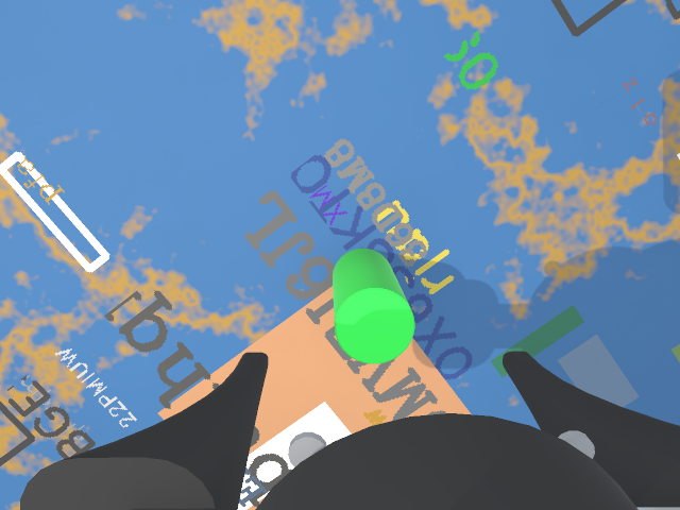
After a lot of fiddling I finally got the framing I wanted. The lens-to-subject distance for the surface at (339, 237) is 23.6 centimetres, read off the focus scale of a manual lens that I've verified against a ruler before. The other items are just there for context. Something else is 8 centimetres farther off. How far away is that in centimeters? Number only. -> 31.6
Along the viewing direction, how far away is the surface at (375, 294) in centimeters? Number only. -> 17.7
